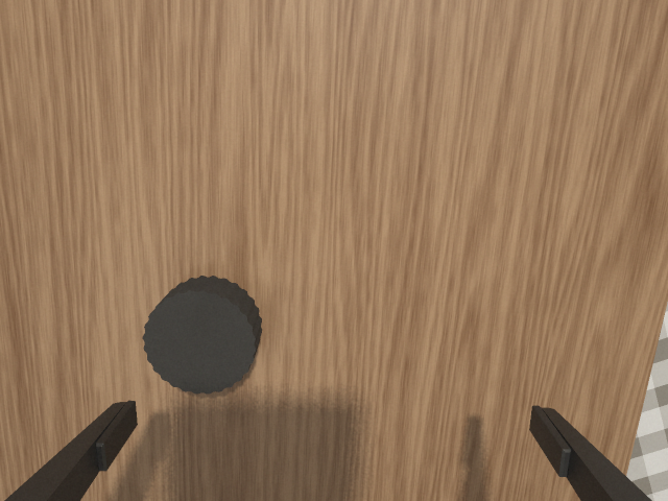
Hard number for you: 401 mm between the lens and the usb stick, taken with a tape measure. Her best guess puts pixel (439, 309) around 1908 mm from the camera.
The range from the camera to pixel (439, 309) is 161 mm.
